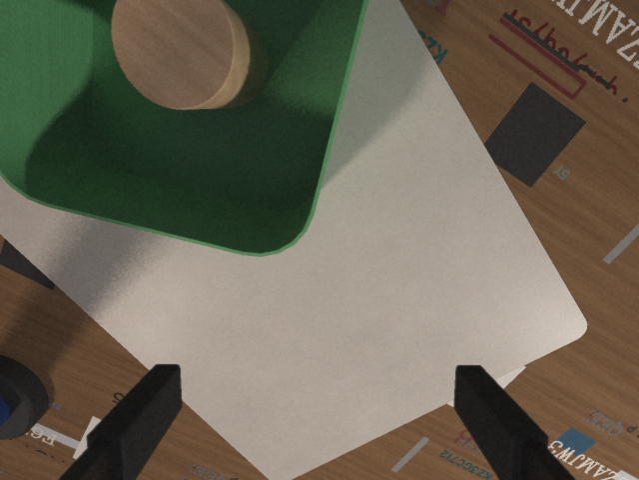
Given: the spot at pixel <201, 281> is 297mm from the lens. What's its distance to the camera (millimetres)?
I'll go with the given 297mm.
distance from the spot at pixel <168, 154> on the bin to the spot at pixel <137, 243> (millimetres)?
I get 81mm.
